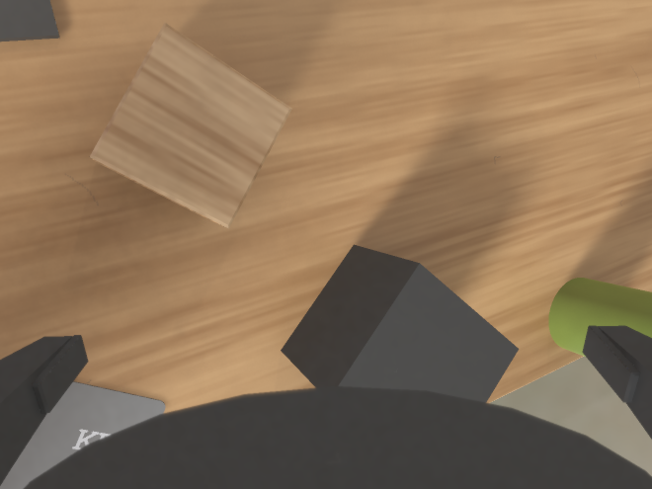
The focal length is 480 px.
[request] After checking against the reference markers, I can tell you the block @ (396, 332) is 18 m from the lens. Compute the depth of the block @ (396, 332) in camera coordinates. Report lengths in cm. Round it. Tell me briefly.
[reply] 18 m can't be right. It looks like about 18 centimeters.
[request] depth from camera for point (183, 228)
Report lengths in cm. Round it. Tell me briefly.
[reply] Approximately 19 centimeters.
